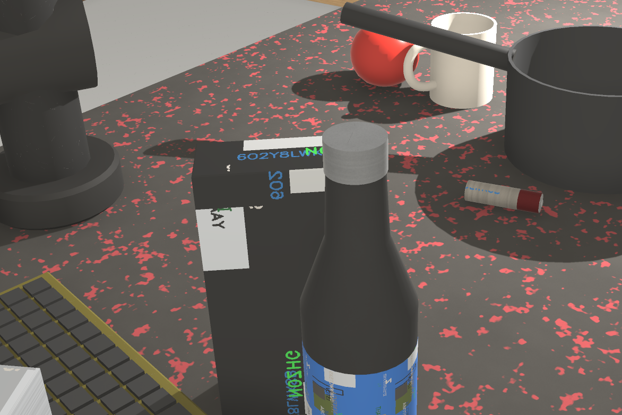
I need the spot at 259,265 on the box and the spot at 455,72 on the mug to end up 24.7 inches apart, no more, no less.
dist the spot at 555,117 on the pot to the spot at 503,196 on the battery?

3.2 inches

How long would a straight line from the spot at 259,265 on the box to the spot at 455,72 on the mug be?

19.3 inches

